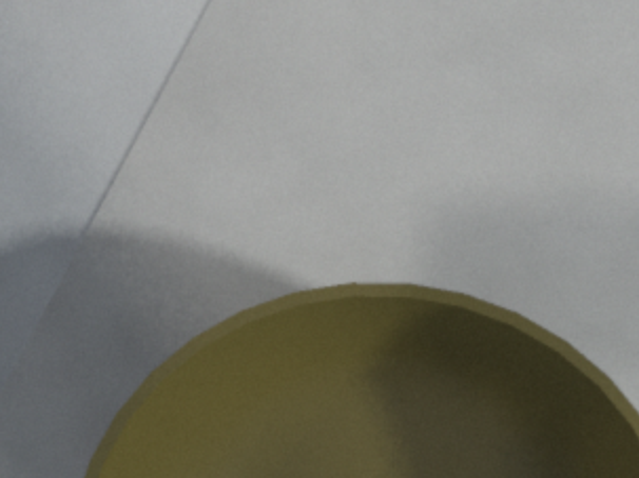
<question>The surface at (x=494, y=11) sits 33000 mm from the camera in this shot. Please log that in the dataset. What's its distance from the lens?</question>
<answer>I think there's been a mix-up: it looks like 232 mm, not 33000 mm.</answer>
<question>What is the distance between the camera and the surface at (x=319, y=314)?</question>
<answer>It's about 217 mm away.</answer>
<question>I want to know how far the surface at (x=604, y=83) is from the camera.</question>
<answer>Looks like 232 mm.</answer>
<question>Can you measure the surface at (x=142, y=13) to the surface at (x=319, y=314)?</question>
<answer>It's about 89 mm.</answer>
